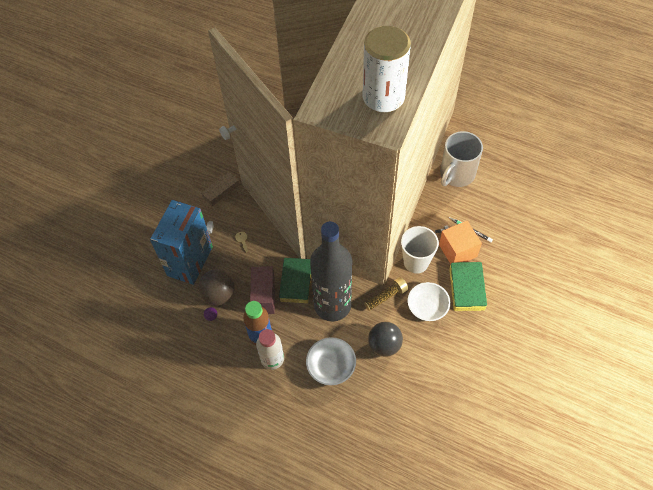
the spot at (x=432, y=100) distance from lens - 1.28 metres
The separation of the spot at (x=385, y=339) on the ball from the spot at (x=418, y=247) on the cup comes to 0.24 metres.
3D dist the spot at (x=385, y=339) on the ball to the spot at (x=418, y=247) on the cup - 0.24 metres
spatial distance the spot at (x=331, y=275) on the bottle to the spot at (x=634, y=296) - 0.65 metres
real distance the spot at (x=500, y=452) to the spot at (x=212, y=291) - 0.63 metres
